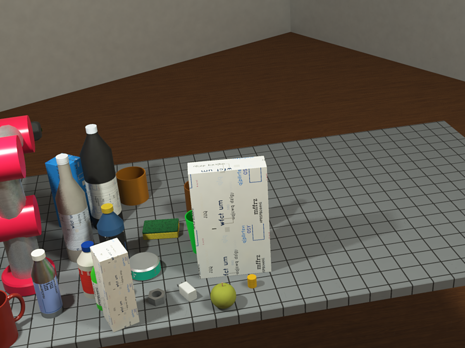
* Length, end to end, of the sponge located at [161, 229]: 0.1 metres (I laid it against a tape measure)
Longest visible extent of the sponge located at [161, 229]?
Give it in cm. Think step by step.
True size = 10.0 cm (as stated)
Answer: 10.0 cm
